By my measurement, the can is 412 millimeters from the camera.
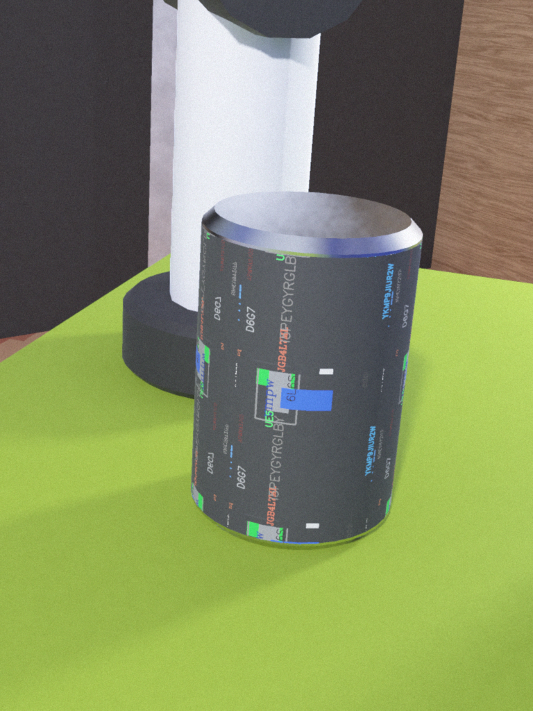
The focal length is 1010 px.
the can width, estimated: 93 millimeters
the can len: 164 millimeters
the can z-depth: 412 millimeters
